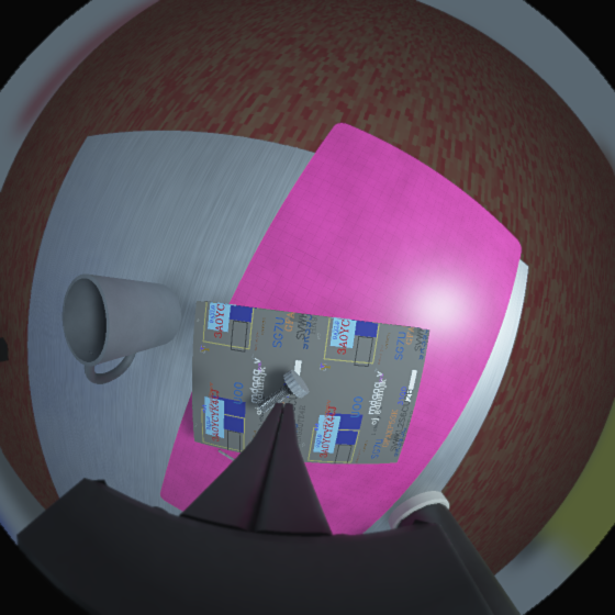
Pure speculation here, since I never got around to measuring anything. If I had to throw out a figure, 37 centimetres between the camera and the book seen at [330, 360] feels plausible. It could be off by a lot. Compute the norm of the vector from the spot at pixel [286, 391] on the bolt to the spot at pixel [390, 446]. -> 12.6 centimetres
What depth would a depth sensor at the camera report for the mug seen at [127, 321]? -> 13 centimetres
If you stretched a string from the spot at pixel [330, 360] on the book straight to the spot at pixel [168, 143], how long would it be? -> 32.1 centimetres
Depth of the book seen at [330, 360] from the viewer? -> 19.5 centimetres
